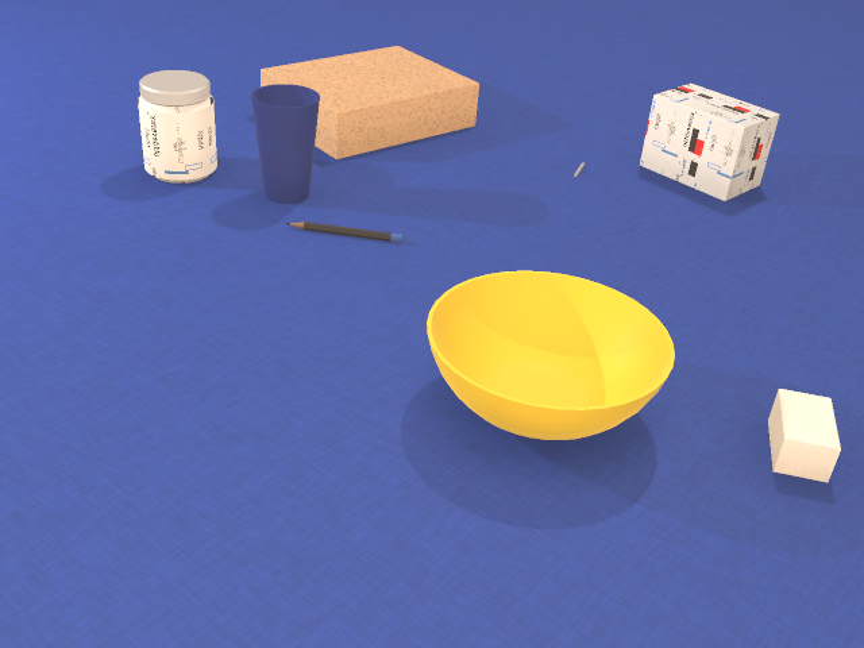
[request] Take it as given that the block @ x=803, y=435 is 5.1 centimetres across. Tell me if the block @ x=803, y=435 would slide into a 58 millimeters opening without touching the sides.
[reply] Yes.
